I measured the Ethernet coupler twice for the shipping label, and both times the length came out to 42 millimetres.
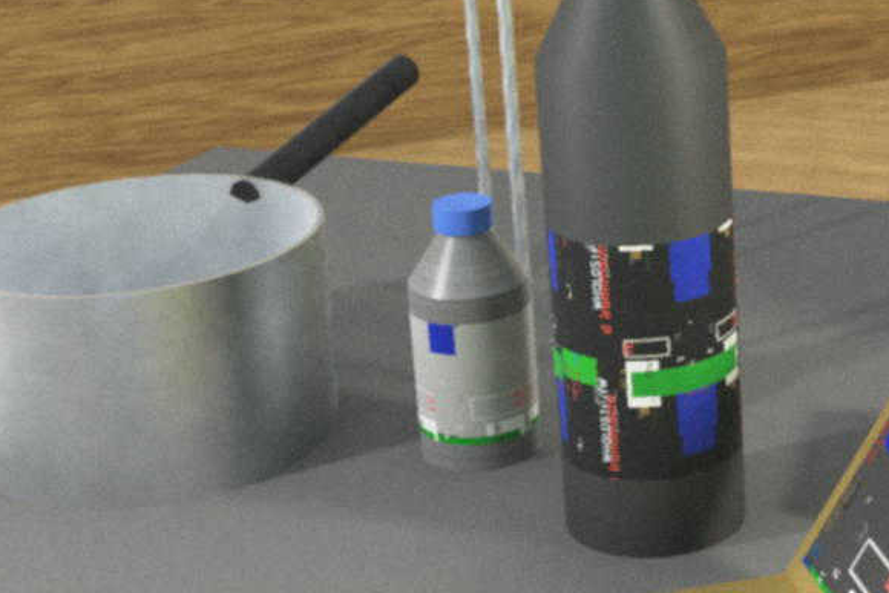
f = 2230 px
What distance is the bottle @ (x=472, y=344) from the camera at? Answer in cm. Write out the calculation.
Physical span ≈ 14.3 cm
Opposite edges: (460, 193), (483, 470)
Span in pixels = √((483 − 460)² + (470 − 193)²) = 278 px
Distance = focal length × physical span / span in pixels = 2230 × 14.3 / 278 = 114.7 cm
